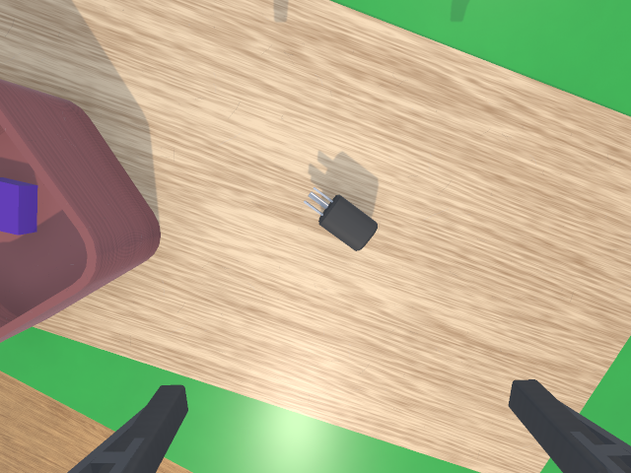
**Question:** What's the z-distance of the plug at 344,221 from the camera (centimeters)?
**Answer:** 20.5 centimetres

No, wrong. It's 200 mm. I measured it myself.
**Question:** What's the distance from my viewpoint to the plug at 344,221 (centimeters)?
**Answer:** 20 centimetres

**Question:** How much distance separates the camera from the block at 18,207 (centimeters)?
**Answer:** 22.2 centimetres

